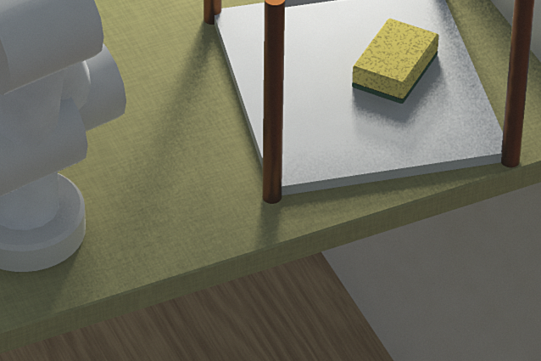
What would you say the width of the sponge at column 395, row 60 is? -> 0.06 metres
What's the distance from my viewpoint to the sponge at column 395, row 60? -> 2.82 metres
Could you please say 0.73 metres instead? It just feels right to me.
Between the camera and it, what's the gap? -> 2.82 metres
